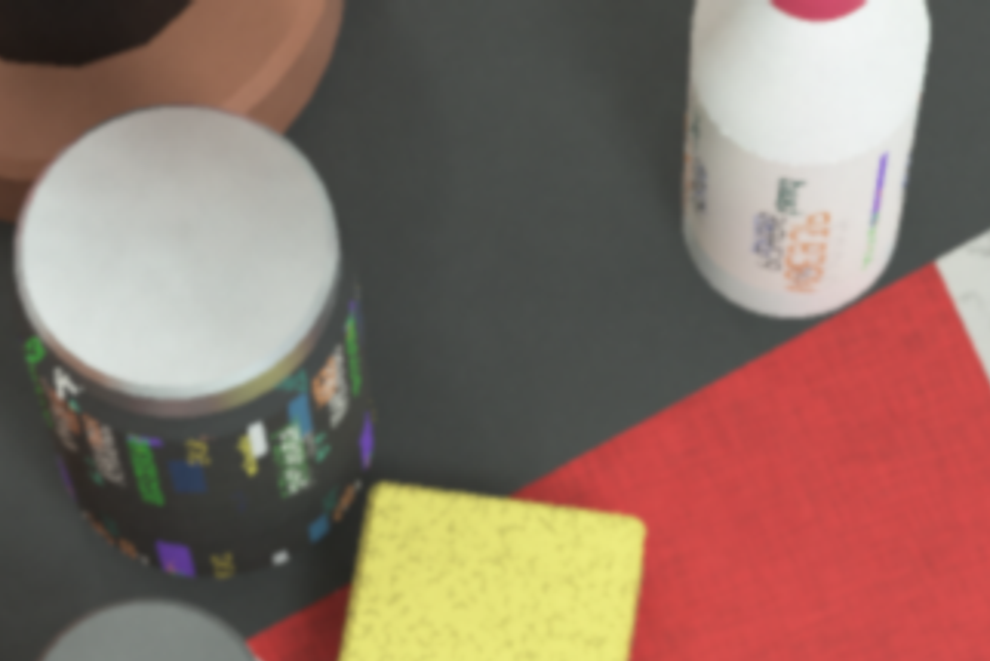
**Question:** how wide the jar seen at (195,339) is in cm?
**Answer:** My estimate is 7.7 cm.

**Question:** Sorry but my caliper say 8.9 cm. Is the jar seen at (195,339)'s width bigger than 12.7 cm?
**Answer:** no

